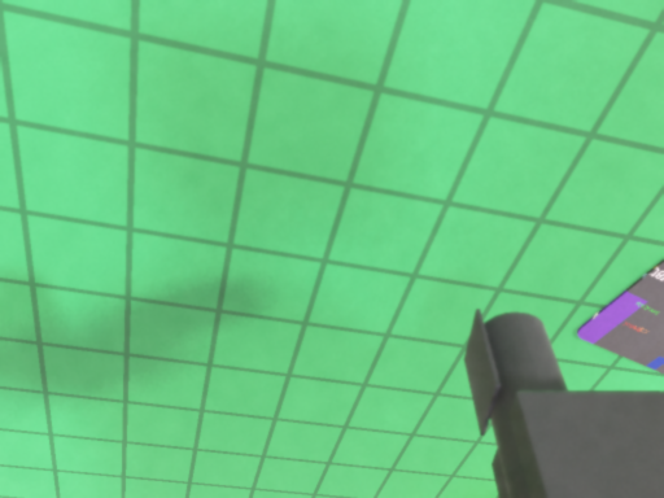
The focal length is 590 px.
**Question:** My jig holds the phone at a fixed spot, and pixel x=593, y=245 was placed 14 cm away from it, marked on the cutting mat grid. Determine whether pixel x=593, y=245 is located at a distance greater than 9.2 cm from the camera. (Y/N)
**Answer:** Y.

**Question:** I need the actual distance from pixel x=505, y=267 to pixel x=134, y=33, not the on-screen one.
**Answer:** ~9.7 cm.

